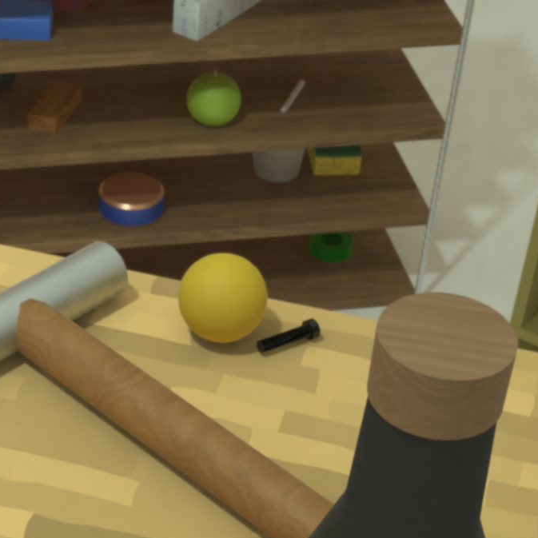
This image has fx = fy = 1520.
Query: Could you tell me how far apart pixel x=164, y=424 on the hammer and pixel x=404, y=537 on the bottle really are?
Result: around 27 centimetres
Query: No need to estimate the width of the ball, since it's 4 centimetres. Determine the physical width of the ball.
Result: 4 centimetres
